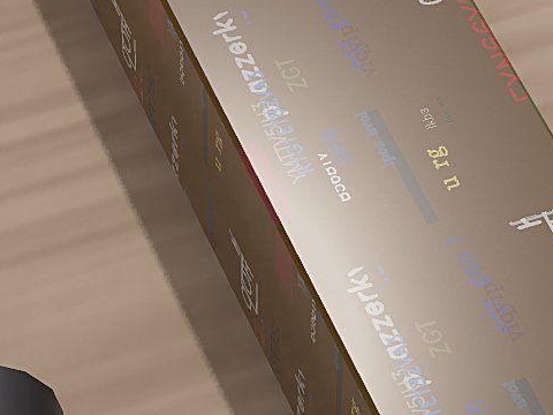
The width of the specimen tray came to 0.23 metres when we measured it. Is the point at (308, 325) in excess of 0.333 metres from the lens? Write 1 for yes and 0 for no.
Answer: 1
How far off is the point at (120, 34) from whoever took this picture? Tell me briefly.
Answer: Seen from the camera, the point at (120, 34) lies at a depth of 0.583 metres.
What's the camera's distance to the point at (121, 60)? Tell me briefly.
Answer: The depth of the point at (121, 60) is 0.588 metres.
